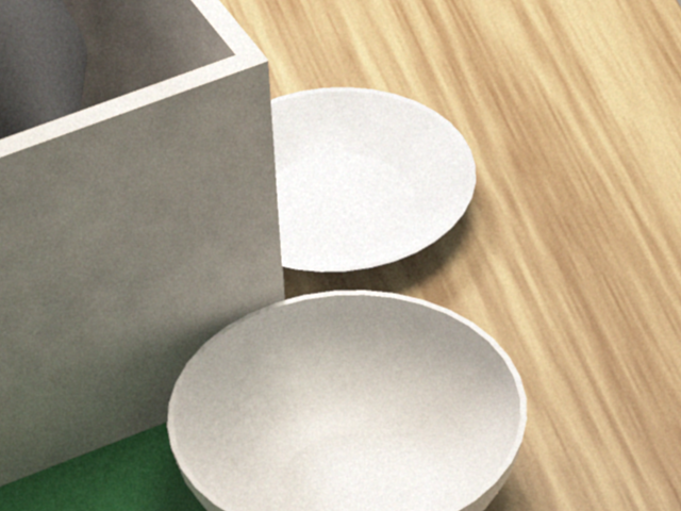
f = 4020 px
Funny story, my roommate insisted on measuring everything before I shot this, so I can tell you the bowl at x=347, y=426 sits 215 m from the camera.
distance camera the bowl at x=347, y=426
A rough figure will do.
It looks closer to 215 cm, so I'd double-check that 215 m.
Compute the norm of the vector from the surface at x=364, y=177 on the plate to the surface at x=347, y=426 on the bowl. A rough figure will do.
approx 21 cm
